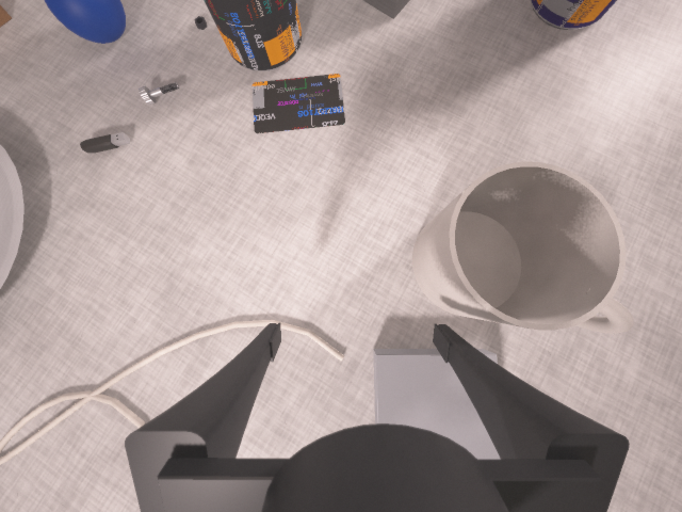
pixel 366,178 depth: 231 millimetres
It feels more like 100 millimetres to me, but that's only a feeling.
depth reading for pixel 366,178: 231 millimetres
